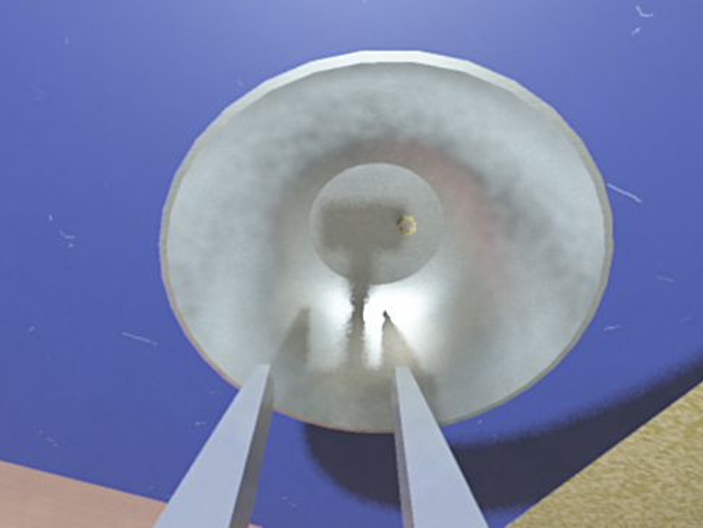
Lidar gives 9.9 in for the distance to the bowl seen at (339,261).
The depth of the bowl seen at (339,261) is 9.9 in.
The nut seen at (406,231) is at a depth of 9.3 in.
